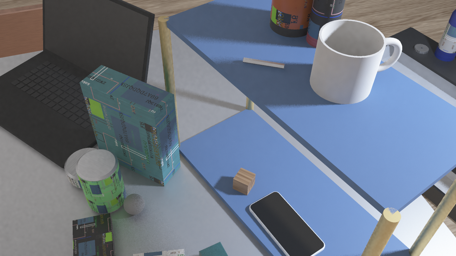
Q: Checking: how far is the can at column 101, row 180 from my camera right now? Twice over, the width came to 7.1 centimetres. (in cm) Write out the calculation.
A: Actual size = 7.1 cm, as given
Opposite edges: (82, 188), (121, 174)
Size in the image = √((121 - 82)² + (188 - 174)²) = 41 px
Focal length ≈ 440 px
Distance from the camera = focal length × actual size / size in the image = 440 × 7.1 / 41 = 76.2 cm
